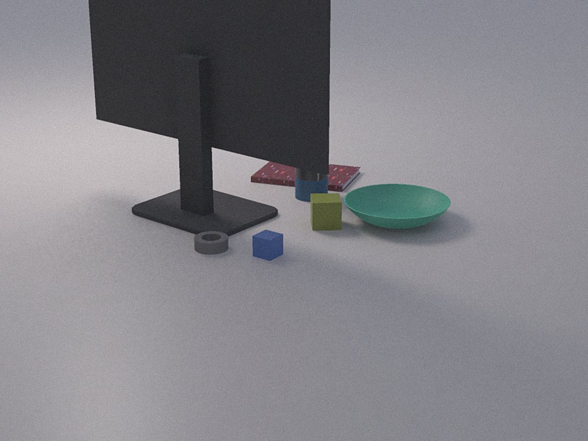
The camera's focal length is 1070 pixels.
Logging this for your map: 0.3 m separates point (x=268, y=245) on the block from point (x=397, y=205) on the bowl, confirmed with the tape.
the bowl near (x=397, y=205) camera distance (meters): 1.7
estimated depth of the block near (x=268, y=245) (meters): 1.5
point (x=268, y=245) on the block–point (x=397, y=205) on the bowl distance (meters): 0.3
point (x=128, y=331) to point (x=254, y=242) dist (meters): 0.3
